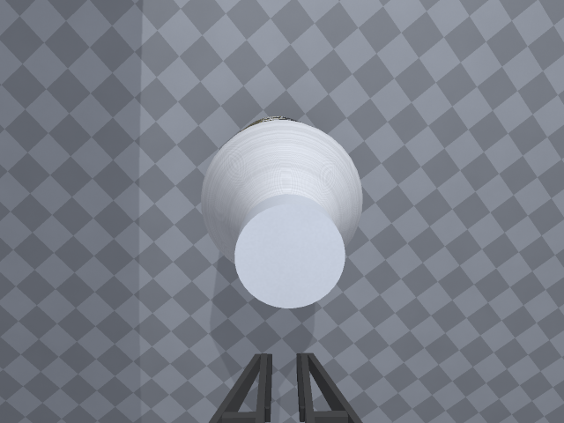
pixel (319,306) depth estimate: 0.35 m
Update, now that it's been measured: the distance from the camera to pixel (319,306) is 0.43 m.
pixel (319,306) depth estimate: 0.43 m
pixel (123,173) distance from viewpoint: 0.39 m
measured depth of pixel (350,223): 0.2 m
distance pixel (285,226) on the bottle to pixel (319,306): 0.32 m
